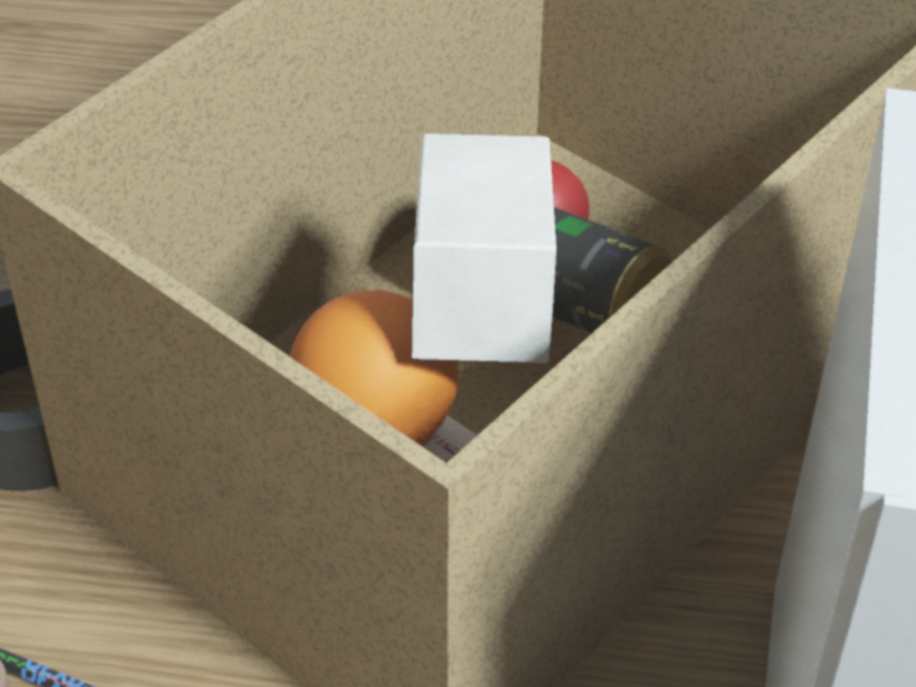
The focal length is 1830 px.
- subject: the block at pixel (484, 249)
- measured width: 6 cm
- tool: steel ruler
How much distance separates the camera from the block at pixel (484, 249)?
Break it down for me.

Actual span ~ 6.0 cm, as given
Opposite edges: (416, 246), (555, 250)
Span in the image = sqrt((555 - 416)**2 + (250 - 246)**2) = 139 px
Depth = focal length * actual span / span in the image = 1830 * 6.0 / 139 = 79.0 cm
